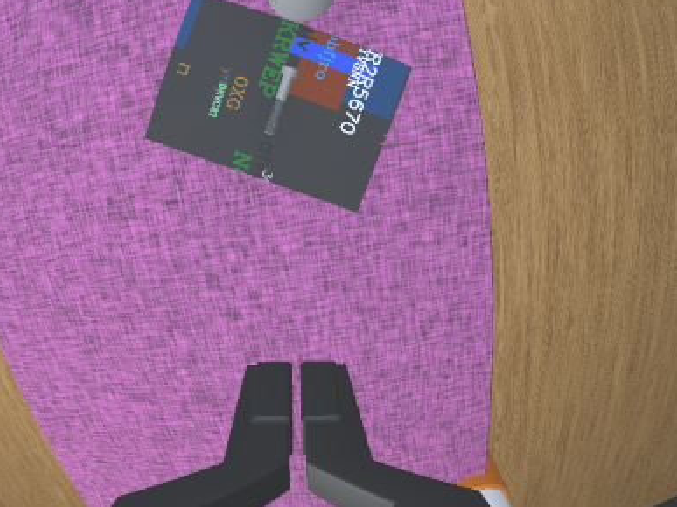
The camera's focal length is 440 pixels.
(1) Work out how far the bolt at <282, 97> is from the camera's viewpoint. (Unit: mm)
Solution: 300 mm
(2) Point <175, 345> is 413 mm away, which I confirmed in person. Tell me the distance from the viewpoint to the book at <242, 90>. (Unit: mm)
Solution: 329 mm
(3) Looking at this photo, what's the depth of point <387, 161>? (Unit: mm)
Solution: 371 mm
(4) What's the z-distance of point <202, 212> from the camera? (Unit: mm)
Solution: 371 mm
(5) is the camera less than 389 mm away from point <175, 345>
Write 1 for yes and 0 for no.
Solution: 0
